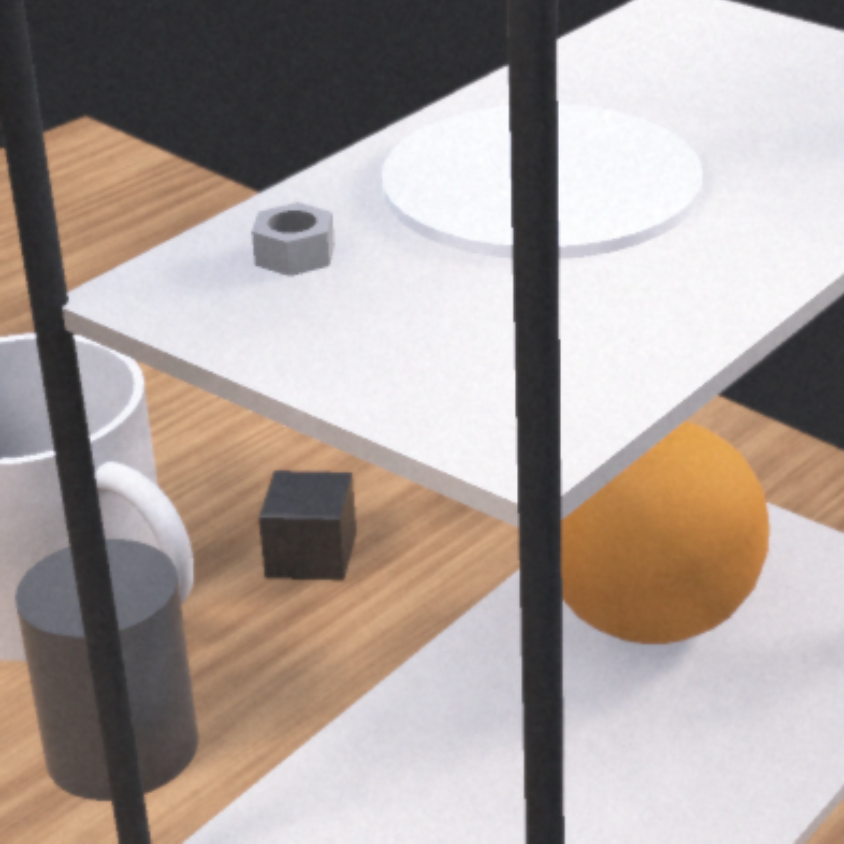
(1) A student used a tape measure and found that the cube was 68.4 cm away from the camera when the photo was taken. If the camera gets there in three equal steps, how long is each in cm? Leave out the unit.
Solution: 22.8
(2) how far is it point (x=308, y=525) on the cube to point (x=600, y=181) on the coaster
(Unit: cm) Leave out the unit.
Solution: 21.7
